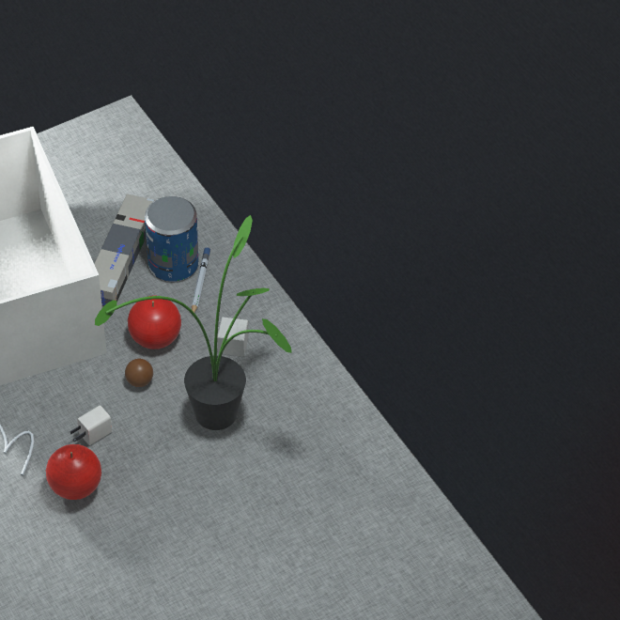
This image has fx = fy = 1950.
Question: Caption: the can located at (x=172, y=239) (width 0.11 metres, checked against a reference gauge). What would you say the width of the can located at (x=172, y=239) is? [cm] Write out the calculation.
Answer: True size = 11.0 cm (as stated)
Answer: 11.0 cm
